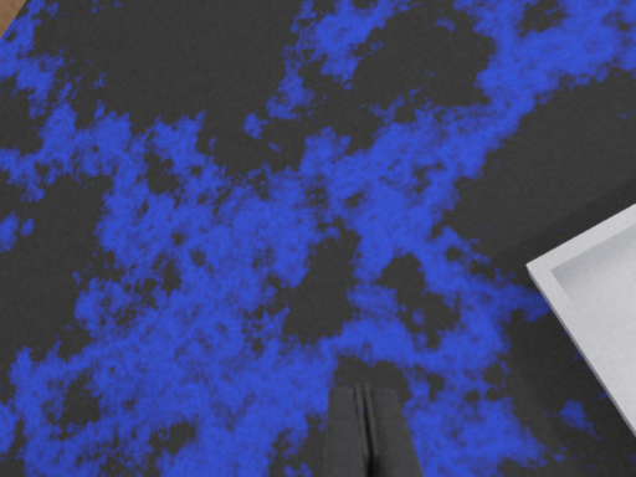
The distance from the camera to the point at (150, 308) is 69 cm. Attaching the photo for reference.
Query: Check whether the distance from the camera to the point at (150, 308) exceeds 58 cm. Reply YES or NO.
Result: YES
